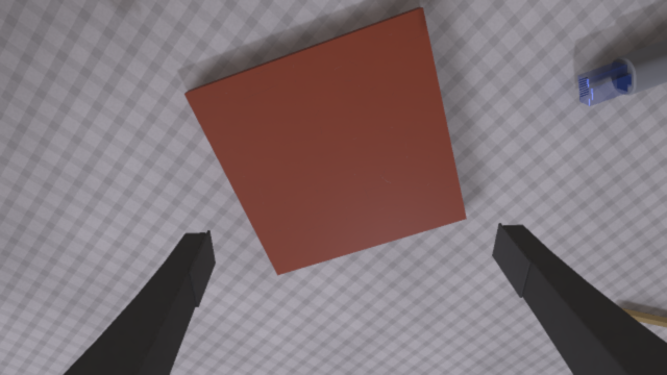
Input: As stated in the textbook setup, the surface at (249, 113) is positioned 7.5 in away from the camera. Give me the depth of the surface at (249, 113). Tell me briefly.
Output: Based on your figure, 7.5 in.
